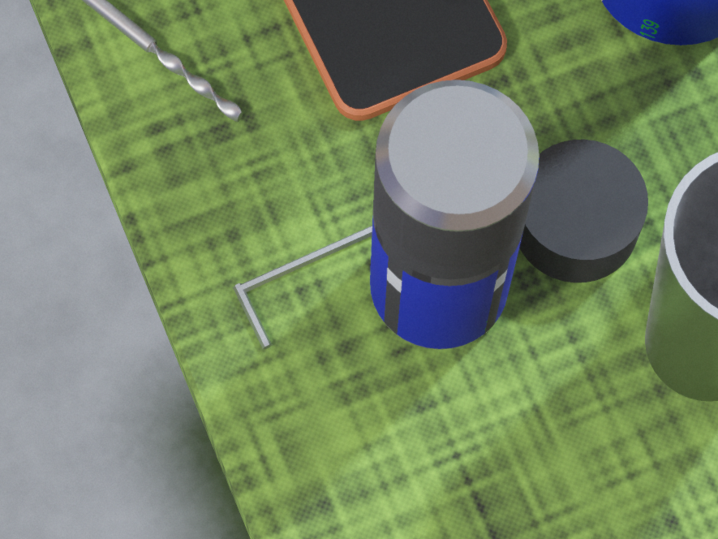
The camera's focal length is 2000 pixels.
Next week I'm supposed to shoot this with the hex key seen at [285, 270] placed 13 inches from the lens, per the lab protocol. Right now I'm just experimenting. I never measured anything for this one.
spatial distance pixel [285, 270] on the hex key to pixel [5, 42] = 32.1 inches
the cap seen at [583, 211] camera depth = 29.7 inches
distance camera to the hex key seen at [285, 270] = 30.3 inches
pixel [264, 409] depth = 29.7 inches
